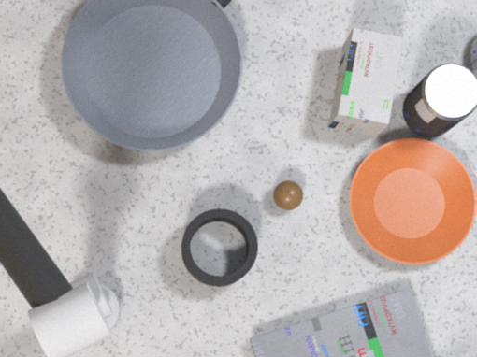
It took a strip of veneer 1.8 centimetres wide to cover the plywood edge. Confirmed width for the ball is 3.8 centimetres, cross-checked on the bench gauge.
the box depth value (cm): 124.3
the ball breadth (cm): 3.8
